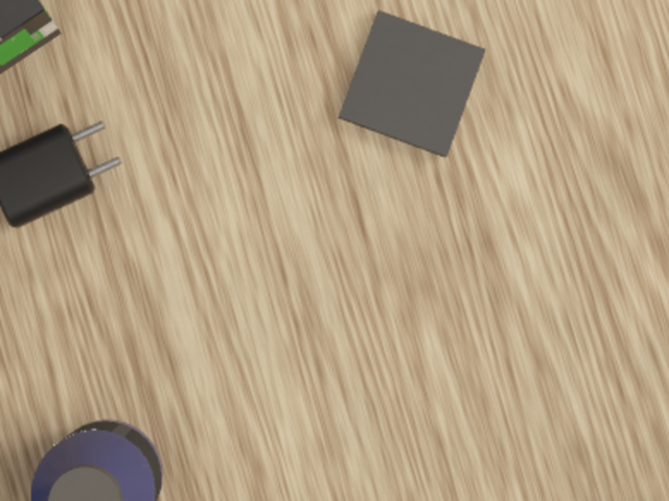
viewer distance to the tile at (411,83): 892 mm
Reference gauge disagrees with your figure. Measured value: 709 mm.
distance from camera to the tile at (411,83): 709 mm
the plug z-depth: 695 mm
